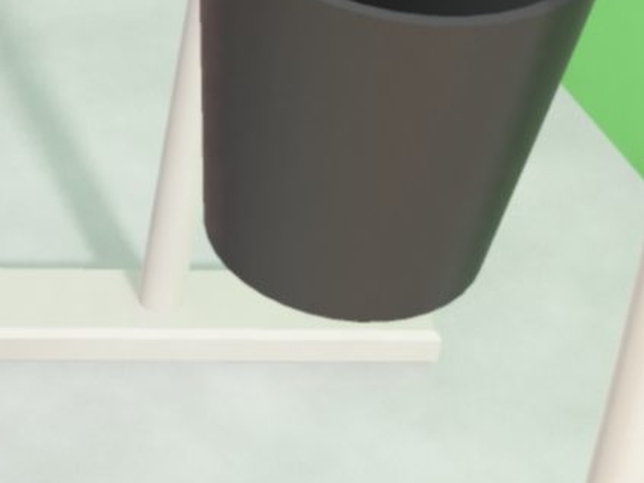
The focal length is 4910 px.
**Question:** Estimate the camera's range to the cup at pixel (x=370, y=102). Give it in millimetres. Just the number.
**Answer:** 934

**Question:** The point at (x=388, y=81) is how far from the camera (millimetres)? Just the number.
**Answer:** 929

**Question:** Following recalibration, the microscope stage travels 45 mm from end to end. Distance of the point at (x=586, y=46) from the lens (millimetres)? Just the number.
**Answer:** 1512

